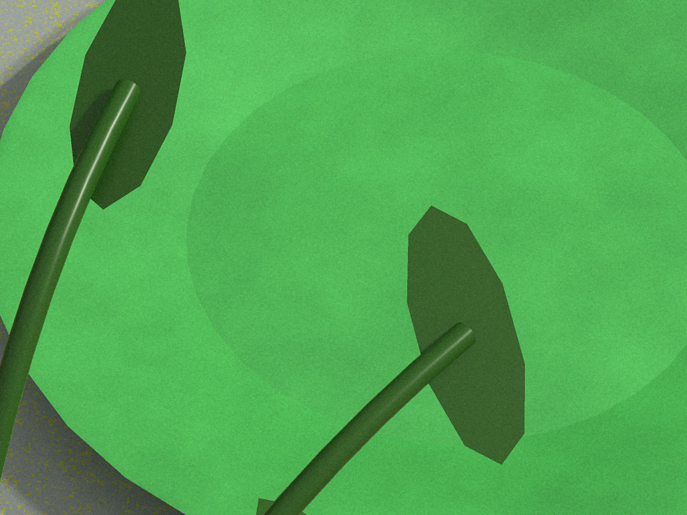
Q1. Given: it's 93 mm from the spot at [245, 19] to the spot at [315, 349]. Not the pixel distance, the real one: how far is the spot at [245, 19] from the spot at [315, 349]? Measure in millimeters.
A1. 93 mm

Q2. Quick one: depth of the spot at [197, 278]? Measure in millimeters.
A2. about 472 mm

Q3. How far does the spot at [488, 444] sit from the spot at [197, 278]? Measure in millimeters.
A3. about 235 mm

